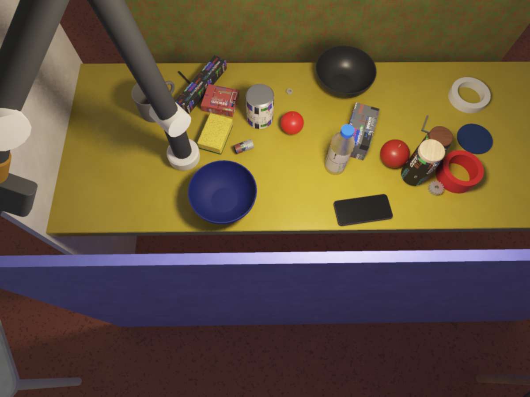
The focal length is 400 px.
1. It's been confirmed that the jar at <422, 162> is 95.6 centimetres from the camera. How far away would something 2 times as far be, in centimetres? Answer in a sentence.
Going by the figure you gave, it's 191.2 centimetres.
